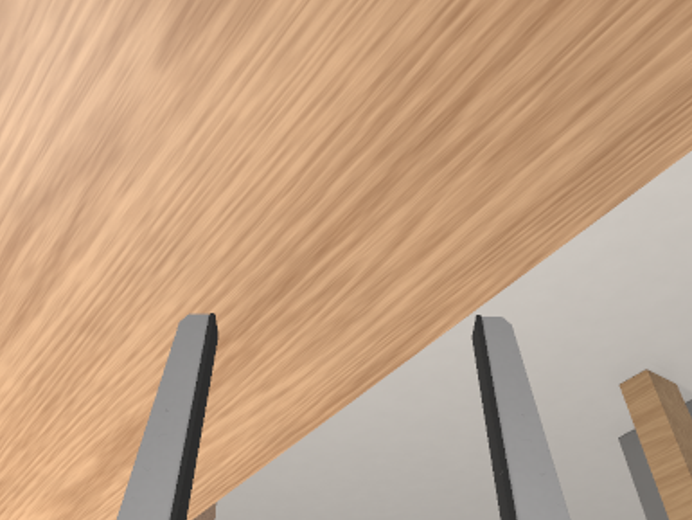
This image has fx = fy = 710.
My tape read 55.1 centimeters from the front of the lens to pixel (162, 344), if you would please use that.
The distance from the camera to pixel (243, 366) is 57.9 centimeters.
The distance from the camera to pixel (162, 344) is 55.1 centimeters.
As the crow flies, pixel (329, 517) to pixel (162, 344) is 312.6 centimeters.
